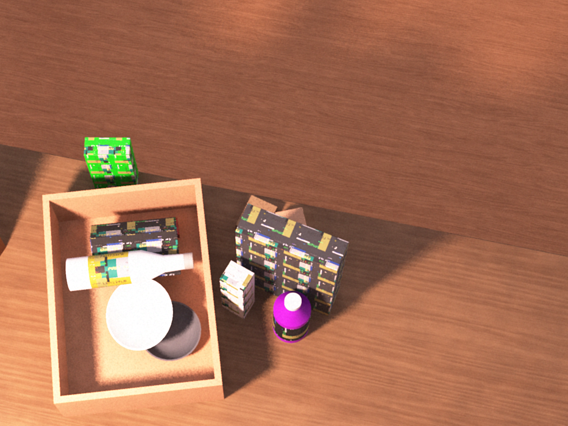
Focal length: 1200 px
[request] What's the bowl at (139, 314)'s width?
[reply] 0.13 m
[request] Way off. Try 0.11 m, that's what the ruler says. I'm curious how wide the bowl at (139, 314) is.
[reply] 0.11 m
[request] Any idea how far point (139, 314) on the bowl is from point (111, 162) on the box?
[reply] Straight line: 0.25 m.
